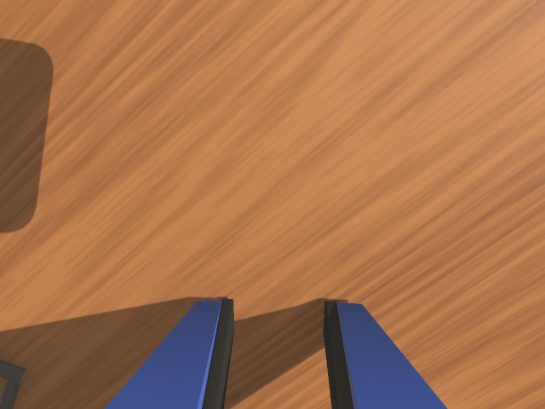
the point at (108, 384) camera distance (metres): 0.12
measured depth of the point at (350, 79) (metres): 0.09
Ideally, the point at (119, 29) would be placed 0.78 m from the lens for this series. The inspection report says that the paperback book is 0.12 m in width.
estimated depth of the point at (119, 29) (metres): 0.09
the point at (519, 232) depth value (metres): 0.1
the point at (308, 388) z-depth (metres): 0.12
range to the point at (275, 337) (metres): 0.11
